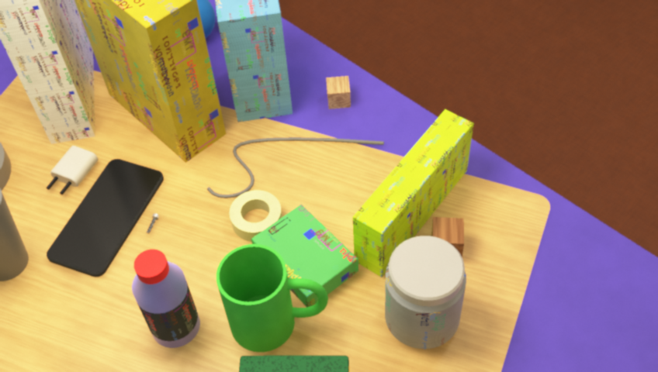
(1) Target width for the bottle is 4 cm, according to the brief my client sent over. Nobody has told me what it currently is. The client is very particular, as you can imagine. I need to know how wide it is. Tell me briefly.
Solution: About 4.9 cm across.
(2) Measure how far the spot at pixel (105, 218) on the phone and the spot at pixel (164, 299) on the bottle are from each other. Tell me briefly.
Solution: Around 20.1 cm, point to point.
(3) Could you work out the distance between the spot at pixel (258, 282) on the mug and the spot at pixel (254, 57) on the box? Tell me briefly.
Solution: Roughly 26 cm.
